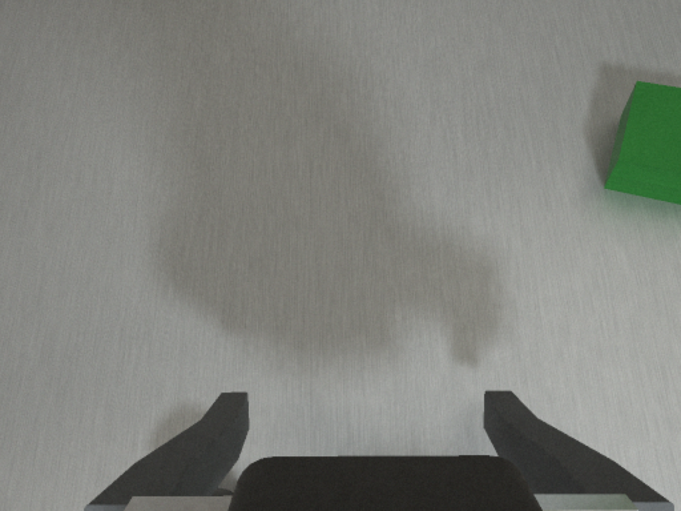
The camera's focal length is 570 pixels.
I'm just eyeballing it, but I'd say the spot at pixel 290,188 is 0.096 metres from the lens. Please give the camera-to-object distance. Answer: About 0.252 metres
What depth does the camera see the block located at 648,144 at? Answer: About 0.205 metres
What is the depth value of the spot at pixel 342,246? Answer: About 0.237 metres
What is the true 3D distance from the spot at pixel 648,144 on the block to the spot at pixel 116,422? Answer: About 0.229 metres
